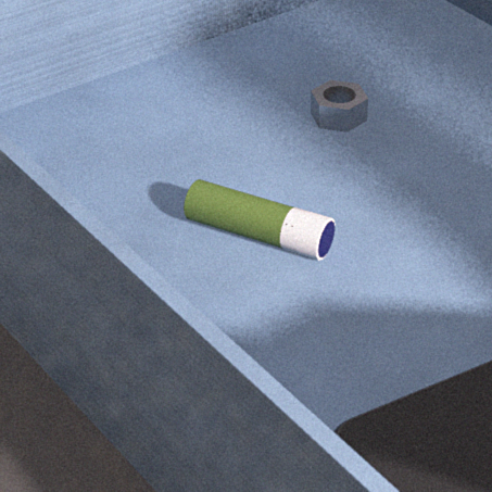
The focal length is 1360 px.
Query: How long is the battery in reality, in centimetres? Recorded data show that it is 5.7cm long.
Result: 5.7 centimetres
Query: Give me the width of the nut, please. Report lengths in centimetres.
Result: 2.4 centimetres
